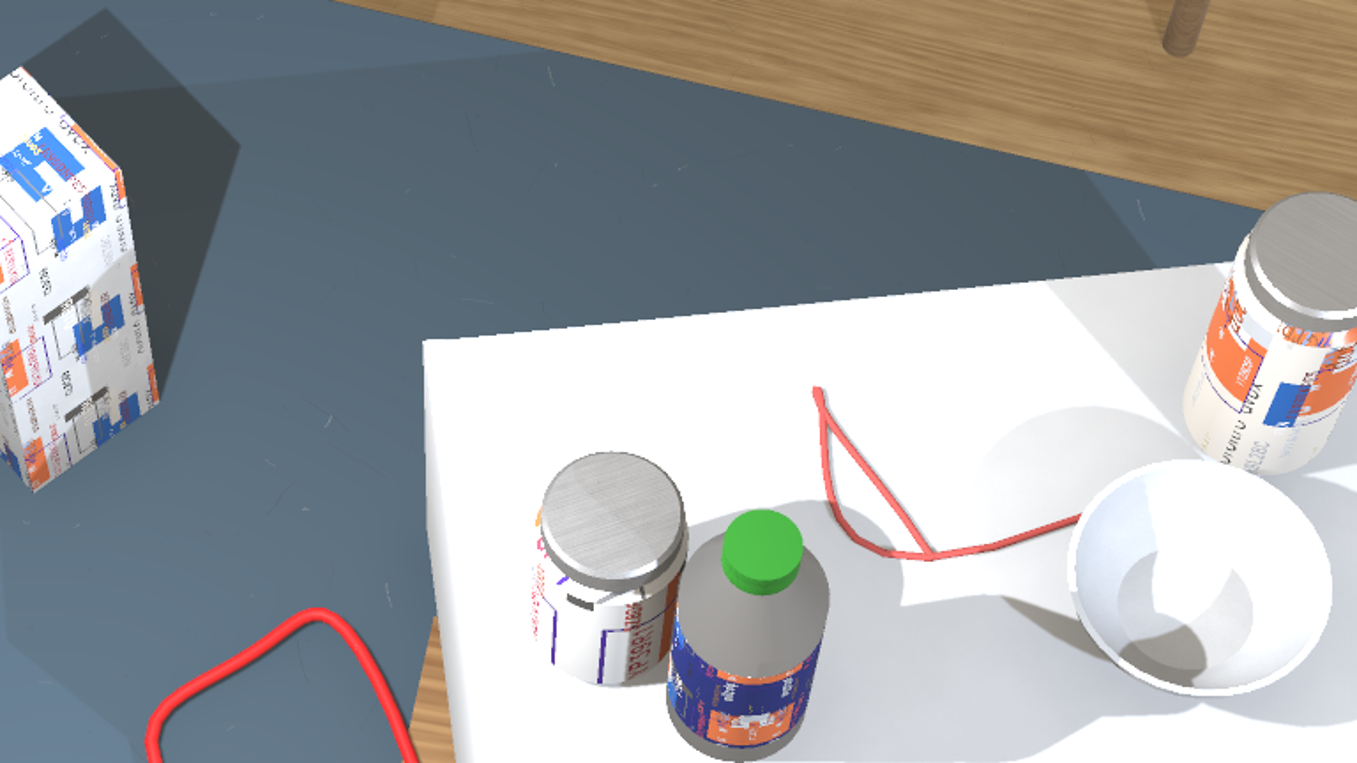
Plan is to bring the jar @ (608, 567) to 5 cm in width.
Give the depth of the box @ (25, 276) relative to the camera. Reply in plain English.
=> Its depth is about 150 cm.
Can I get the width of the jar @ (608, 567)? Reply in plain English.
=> I'd estimate 6 cm.
